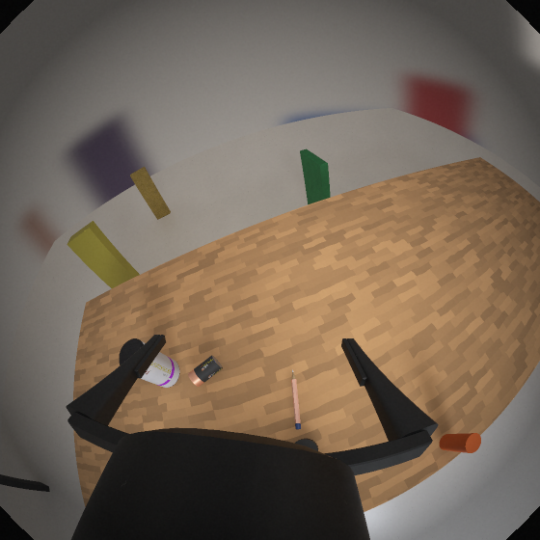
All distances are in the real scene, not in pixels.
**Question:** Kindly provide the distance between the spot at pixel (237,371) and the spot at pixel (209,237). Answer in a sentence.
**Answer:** The spot at pixel (237,371) and the spot at pixel (209,237) are 170.1cm apart.

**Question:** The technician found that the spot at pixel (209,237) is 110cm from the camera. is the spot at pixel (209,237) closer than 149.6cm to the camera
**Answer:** Yes

